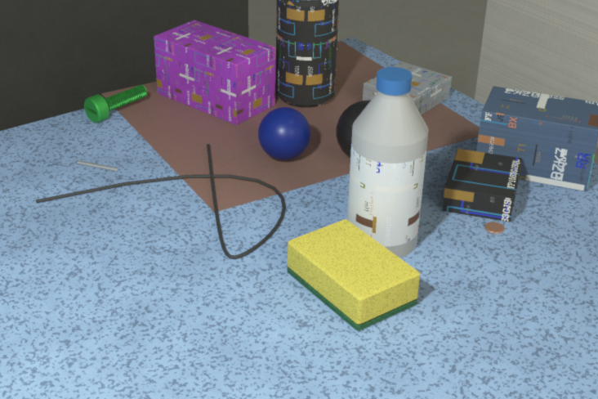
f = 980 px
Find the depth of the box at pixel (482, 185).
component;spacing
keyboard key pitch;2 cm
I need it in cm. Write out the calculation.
True size ≈ 6.6 cm
Edge pixels: (448, 178), (515, 190)
Size in the image = √((515 - 448)² + (190 - 178)²) = 68 px
Depth = focal length × true size / size in the image = 980 × 6.6 / 68 = 95.1 cm
